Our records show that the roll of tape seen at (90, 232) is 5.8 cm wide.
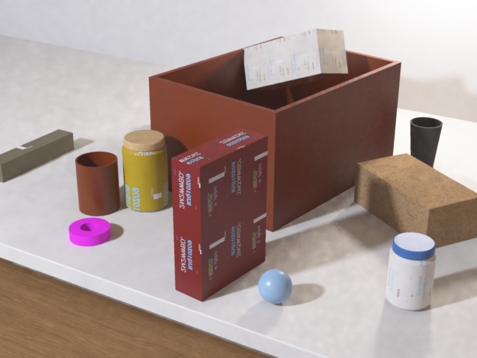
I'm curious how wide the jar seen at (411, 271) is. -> About 5.5 cm
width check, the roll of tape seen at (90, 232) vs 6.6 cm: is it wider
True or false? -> False
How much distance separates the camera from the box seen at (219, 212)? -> About 100.1 cm
